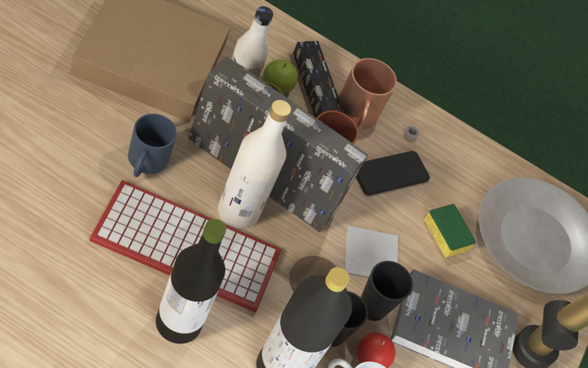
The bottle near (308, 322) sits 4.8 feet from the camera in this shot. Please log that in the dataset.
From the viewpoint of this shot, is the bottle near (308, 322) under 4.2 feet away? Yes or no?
no
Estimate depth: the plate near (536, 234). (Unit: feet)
6.5 feet
